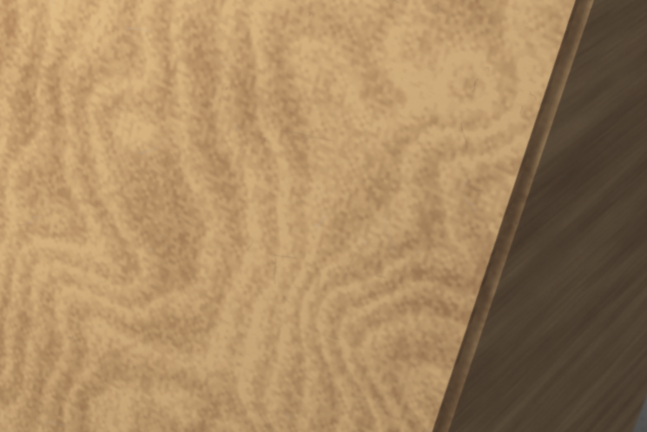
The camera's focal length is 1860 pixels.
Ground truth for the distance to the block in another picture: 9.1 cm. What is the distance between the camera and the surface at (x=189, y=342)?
Close to 56.6 cm.
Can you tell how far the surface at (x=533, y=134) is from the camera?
Close to 48.8 cm.
